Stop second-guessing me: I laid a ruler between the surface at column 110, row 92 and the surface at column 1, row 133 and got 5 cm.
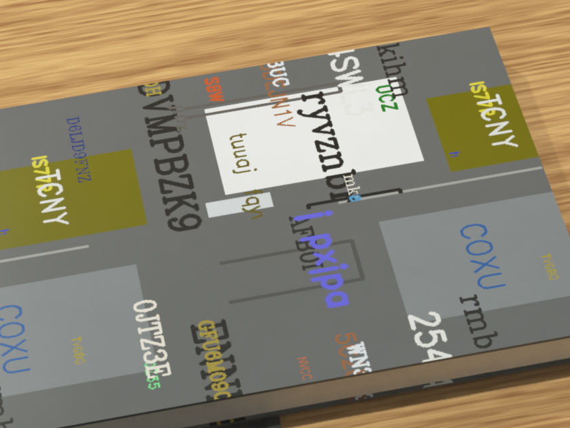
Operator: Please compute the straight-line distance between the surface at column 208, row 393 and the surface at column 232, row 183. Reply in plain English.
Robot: Straight-line distance, the surface at column 208, row 393 to the surface at column 232, row 183: 11.4 cm.
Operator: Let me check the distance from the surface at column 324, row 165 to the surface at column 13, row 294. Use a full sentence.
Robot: The direct distance between the surface at column 324, row 165 and the surface at column 13, row 294 works out to 13.7 cm.
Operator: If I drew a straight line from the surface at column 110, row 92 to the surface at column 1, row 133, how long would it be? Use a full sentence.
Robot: The vector from the surface at column 110, row 92 to the surface at column 1, row 133 has a length of 5 cm.
